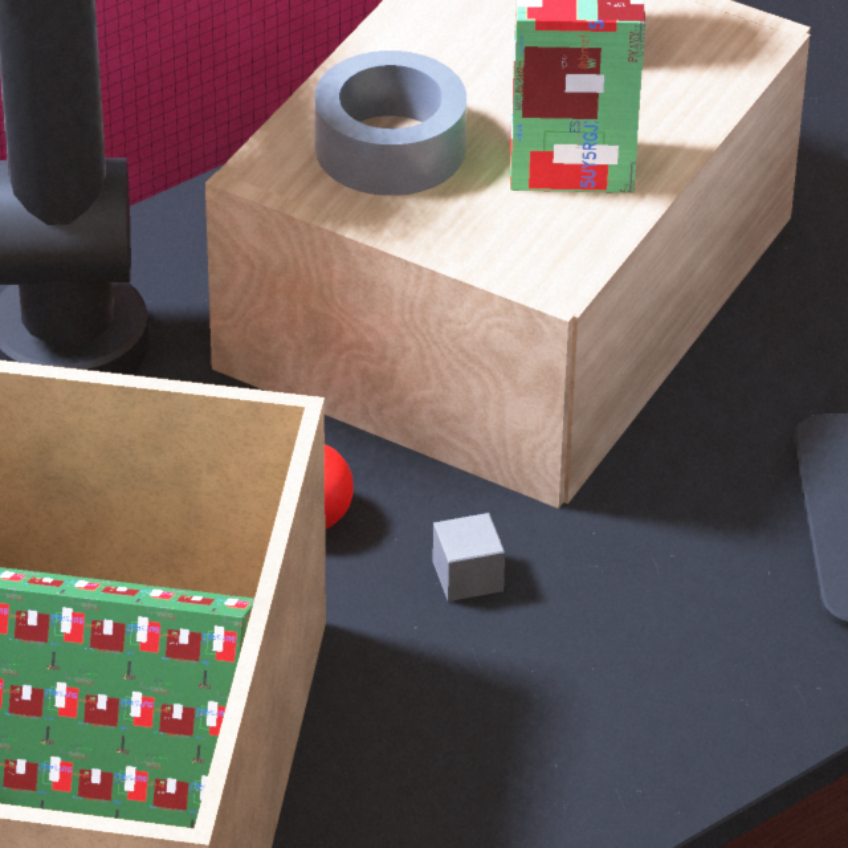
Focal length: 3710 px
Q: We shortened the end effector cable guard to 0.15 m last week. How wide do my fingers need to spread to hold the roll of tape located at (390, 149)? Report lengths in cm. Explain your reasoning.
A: Depth ~ 271.6 cm
Opposite edges: (314, 123), (465, 123)
Apparent span = 465 - 314 = 151 px
Actual span = depth * apparent span / focal length = 271.6 * 151 / 3710 = 11.1 cm
